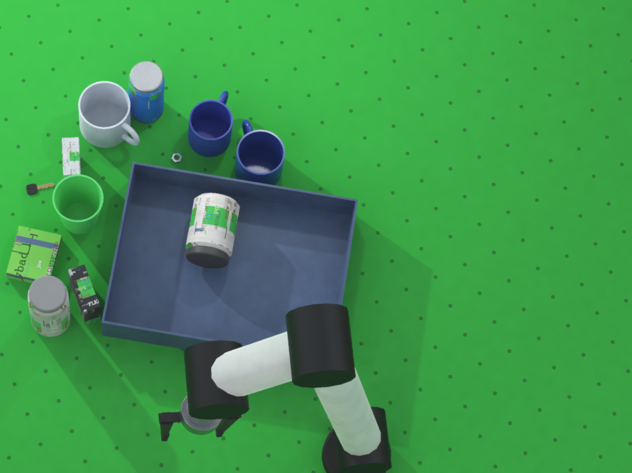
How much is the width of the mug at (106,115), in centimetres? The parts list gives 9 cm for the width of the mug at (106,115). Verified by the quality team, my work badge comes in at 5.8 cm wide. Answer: 9 cm
